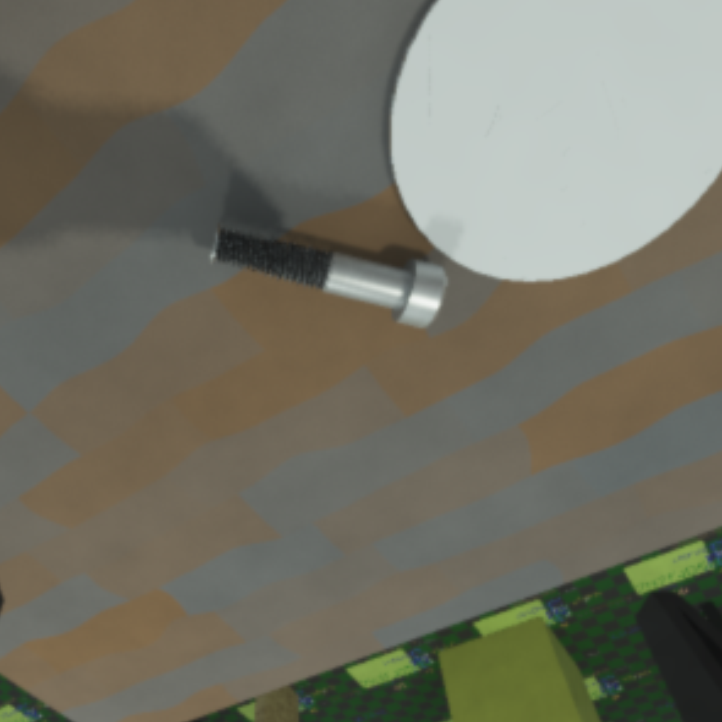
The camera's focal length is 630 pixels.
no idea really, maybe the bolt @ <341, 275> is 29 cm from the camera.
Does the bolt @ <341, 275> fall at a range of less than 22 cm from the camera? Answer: Yes
